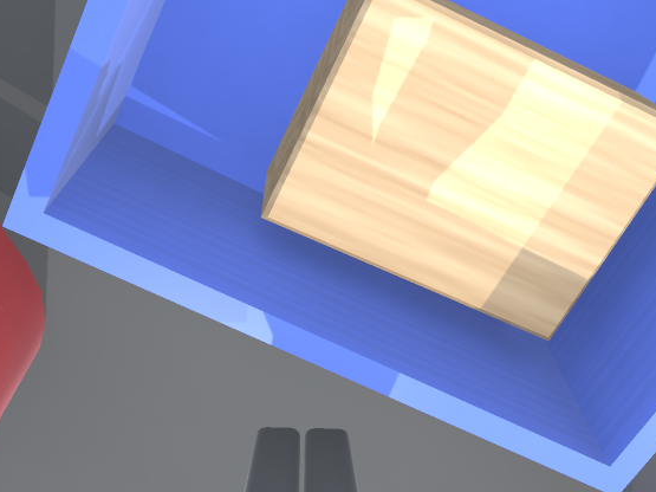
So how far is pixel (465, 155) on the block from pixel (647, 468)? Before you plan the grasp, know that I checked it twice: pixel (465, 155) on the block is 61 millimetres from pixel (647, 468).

61 millimetres

